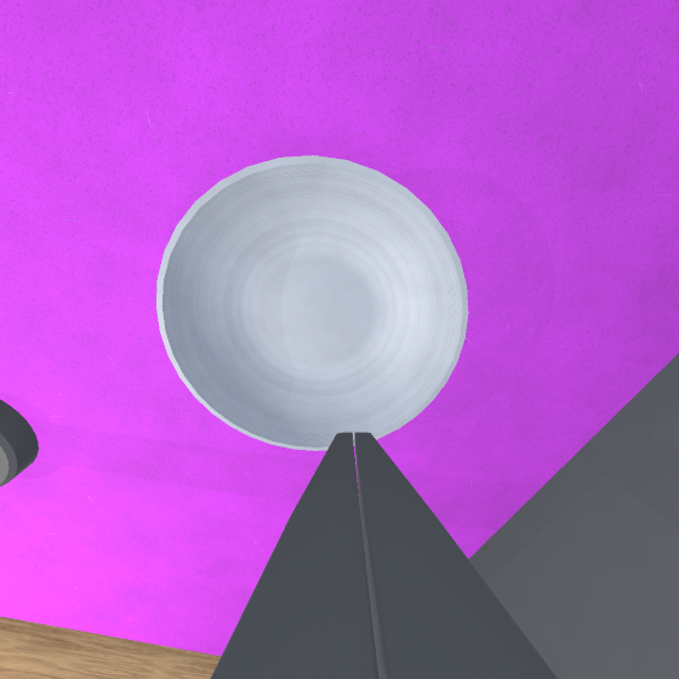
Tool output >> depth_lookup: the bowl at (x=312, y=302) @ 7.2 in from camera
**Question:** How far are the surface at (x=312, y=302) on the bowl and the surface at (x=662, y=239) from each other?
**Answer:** It comes to 8.7 in.

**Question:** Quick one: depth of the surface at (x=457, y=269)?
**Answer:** That's 5.6 in.

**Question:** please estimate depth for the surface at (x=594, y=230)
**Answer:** 6.8 in from the camera.

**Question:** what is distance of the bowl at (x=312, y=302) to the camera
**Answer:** According to the information above, 7.2 in.

